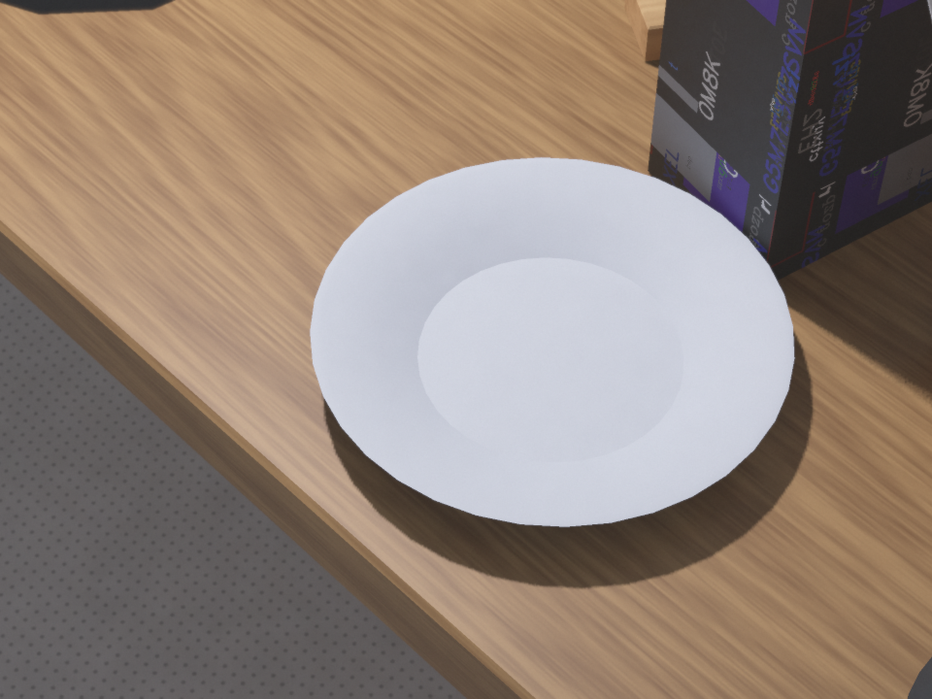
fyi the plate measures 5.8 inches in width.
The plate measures 5.8 inches across.
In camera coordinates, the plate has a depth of 26.4 inches.
